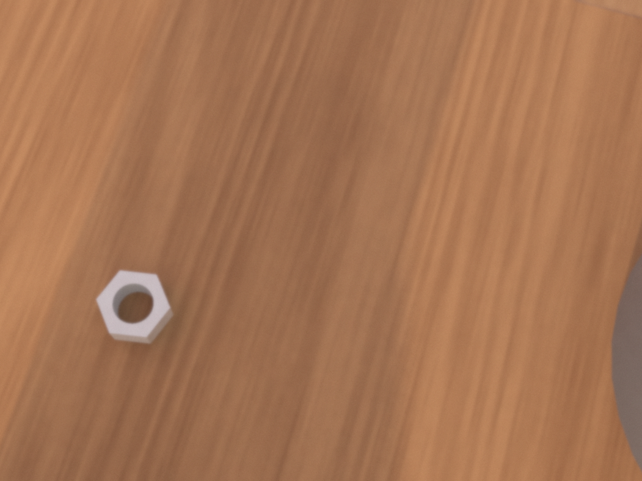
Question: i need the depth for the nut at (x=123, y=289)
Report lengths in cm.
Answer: 19 centimeters.

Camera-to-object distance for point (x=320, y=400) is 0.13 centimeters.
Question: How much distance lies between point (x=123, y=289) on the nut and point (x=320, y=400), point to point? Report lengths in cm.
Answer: 5 centimeters.

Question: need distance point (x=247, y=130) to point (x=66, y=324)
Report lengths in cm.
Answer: 6 centimeters.

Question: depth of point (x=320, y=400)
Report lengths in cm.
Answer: About 20 centimeters, going by the photo. Is 0.13 centimeters a typo?

